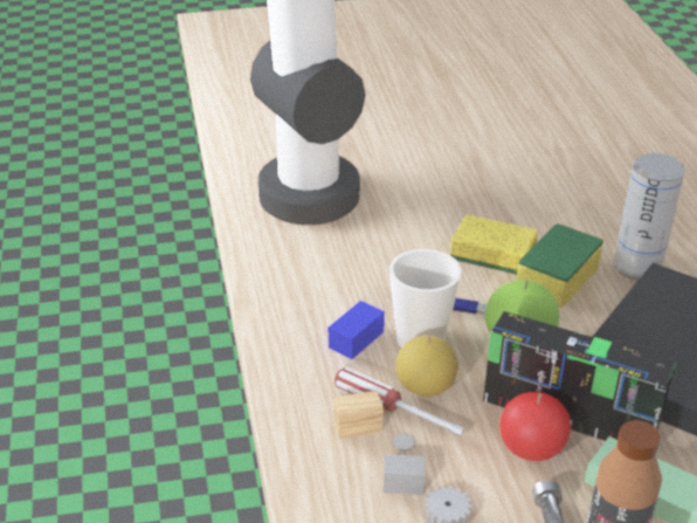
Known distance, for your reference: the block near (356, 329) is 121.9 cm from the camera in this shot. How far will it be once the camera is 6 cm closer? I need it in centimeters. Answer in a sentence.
That would be 115.9 cm.
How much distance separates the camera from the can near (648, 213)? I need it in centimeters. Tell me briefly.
Depth: 128.9 cm.
